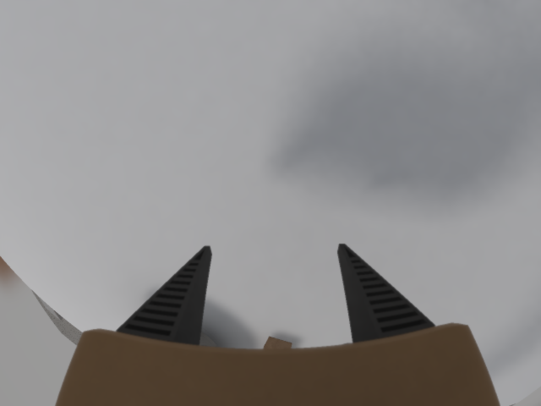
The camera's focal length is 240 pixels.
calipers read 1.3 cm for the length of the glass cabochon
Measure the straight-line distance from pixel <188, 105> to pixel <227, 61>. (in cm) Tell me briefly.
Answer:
Pixel <188, 105> and pixel <227, 61> are 3.5 cm apart.
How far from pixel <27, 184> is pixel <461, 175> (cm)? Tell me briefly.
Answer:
The Euclidean distance from pixel <461, 175> to pixel <27, 184> measures 46.2 cm.
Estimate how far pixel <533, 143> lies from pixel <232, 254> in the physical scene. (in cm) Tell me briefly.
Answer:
The segment joining pixel <232, 254> and pixel <533, 143> has a length of 22.6 cm.
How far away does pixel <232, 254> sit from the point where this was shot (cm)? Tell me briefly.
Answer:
Relative to the camera, pixel <232, 254> sits at a depth of 17.2 cm.
